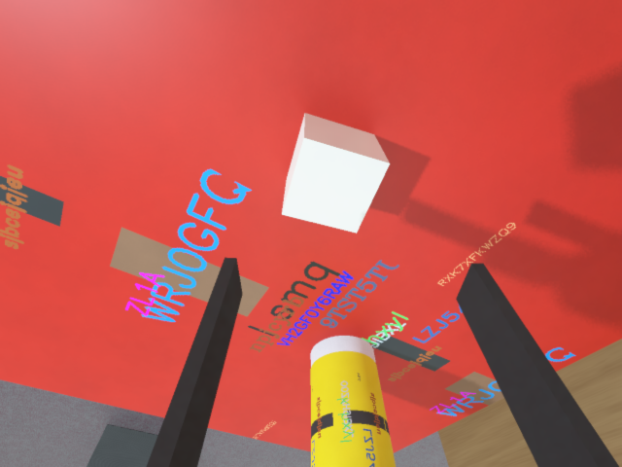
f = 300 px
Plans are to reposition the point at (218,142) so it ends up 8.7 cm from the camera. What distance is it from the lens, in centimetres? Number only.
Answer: 16.4
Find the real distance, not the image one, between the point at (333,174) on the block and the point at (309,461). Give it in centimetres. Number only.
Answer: 273.6
